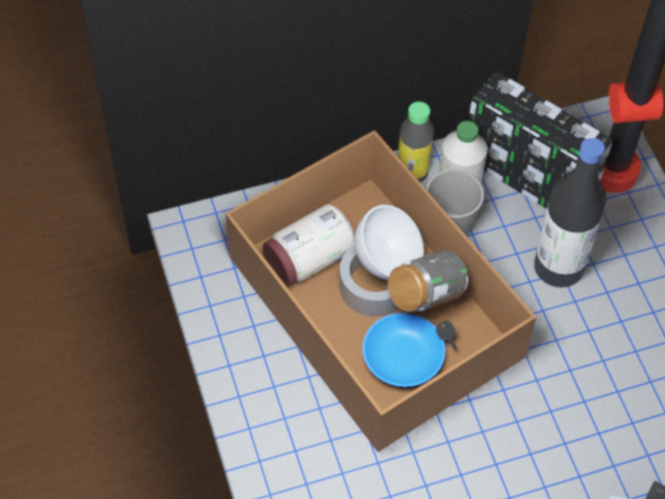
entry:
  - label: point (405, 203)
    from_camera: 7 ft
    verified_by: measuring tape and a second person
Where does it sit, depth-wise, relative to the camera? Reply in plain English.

That's 7 ft.

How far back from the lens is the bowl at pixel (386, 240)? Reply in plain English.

Depth: 6.8 ft.

